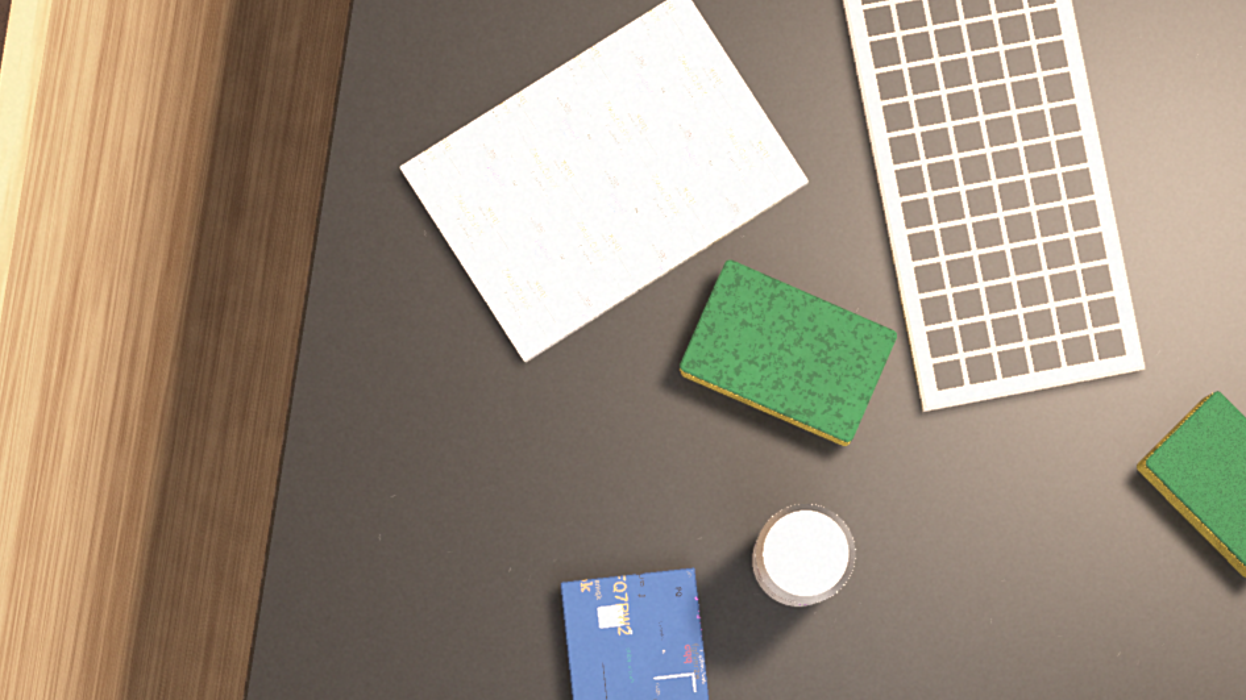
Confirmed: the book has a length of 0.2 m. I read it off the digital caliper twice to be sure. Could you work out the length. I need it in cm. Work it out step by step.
Real span = 20.0 cm (your figure)
No estimate is needed, so the answer is 20.0 cm.
